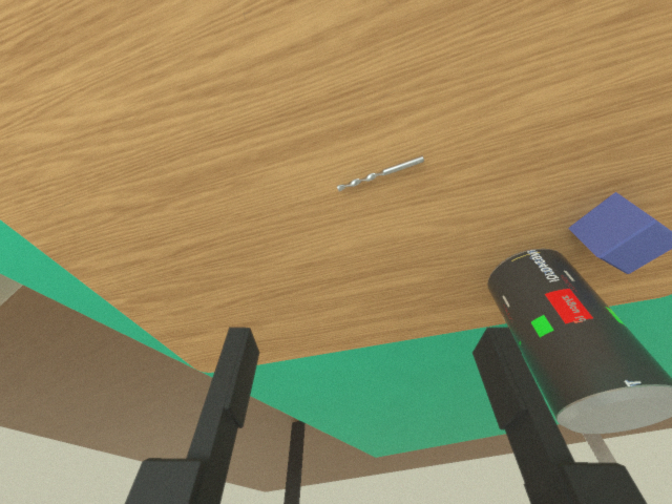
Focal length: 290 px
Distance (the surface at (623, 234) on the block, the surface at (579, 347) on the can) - 3 in
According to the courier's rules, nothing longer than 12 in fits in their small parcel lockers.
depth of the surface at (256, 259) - 10 in
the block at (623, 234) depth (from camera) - 8 in
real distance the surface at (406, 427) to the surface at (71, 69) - 25 in
